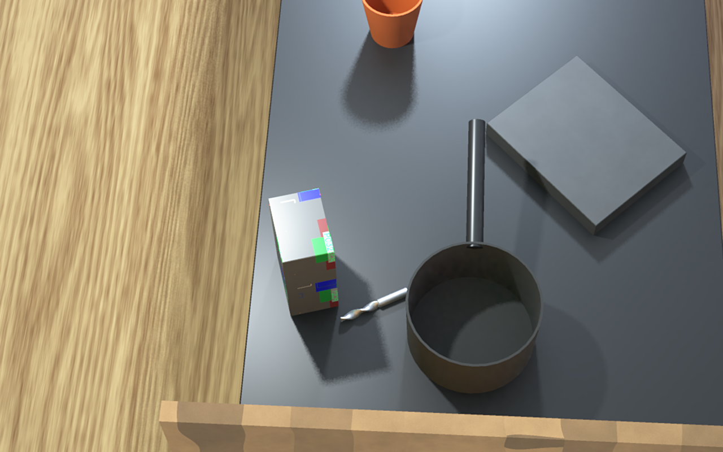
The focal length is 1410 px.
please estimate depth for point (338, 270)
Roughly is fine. It's roughly 1.9 m from the lens.
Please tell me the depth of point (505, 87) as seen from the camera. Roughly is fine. It's about 2 m away.
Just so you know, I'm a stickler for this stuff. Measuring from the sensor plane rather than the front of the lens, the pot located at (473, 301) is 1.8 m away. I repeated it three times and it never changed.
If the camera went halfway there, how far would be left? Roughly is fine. That would be 0.9 m.
